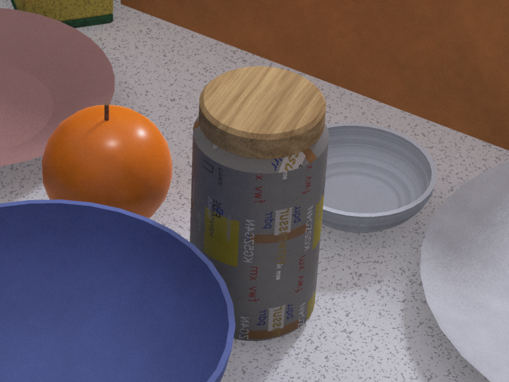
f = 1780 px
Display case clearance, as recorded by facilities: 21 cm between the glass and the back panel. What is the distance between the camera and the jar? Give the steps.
Real size ≈ 6.6 cm
Opposite edges: (191, 200), (322, 206)
Apparent size = √((322 − 191)² + (206 − 200)²) = 131 px
Distance from the camera = focal length × real size / apparent size = 1780 × 6.6 / 131 = 89.7 cm
